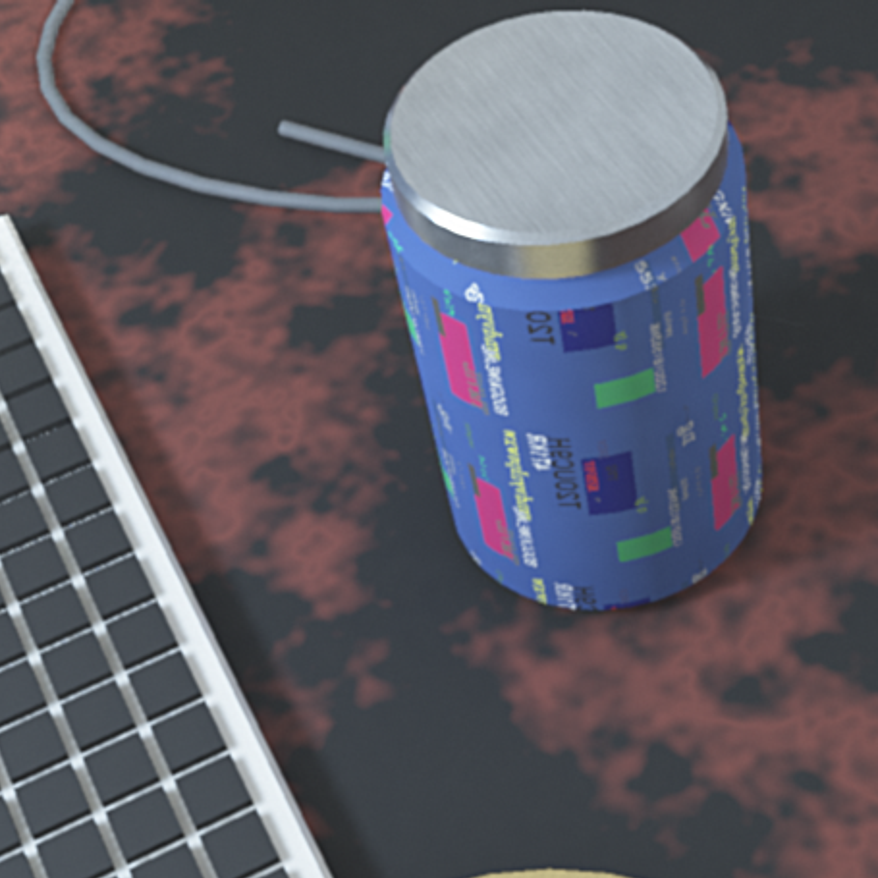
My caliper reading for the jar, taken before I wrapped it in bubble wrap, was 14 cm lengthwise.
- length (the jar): 14 cm
